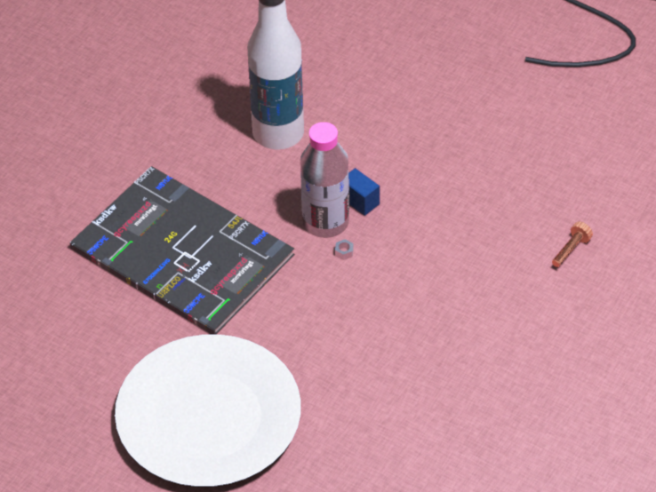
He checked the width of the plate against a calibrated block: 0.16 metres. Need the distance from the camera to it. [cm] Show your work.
Physical size ~ 16.0 cm (given)
Opposite edges: (116, 410), (300, 410)
Size in pixels = 300 - 116 = 184 px
Focal length ~ 2250 px
Distance = focal length * physical size / size in pixels = 2250 * 16.0 / 184 = 195.7 cm
